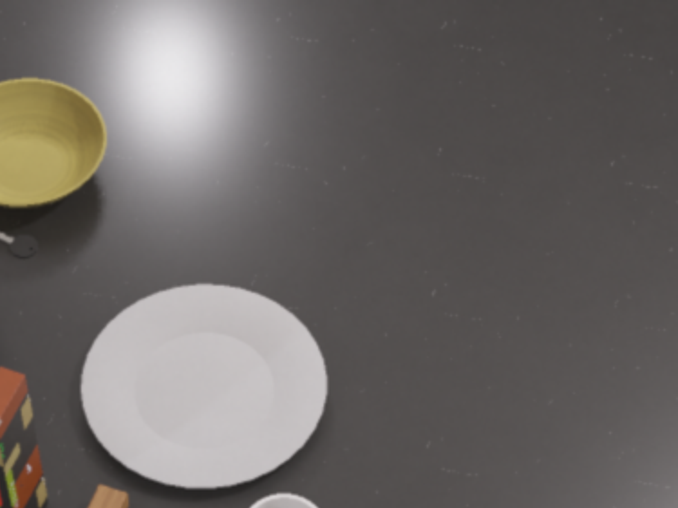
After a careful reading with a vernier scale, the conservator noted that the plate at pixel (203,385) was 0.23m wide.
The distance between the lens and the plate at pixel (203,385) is 1.92m.
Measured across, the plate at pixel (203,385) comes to 0.23m.
